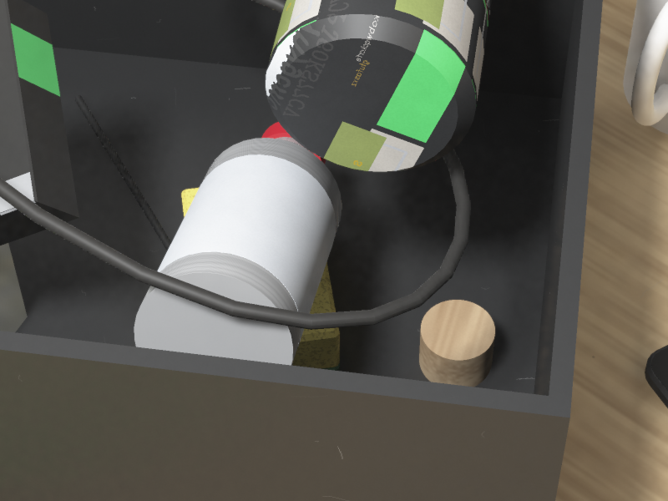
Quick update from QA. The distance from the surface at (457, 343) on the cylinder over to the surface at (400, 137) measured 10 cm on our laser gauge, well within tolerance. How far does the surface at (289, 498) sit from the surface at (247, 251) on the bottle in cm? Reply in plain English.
7.5 cm
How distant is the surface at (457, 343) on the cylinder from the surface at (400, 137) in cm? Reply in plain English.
Straight line: 10 cm.
